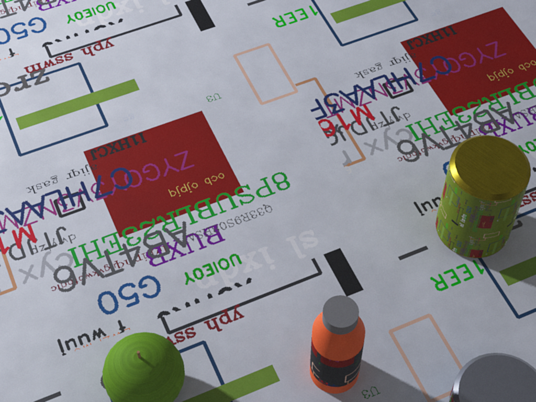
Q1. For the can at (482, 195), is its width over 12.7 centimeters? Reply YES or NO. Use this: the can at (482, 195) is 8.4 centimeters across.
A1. NO

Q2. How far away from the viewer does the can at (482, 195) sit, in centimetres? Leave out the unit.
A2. 106.7

